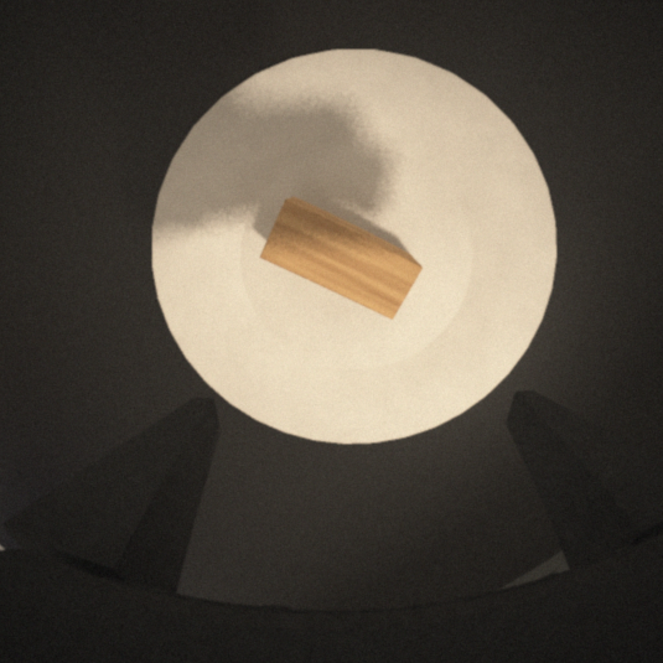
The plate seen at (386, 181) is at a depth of 20.3 cm.
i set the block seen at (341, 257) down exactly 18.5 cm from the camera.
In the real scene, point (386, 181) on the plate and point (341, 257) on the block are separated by 6.2 cm, point to point.
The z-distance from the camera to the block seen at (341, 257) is 18.5 cm.
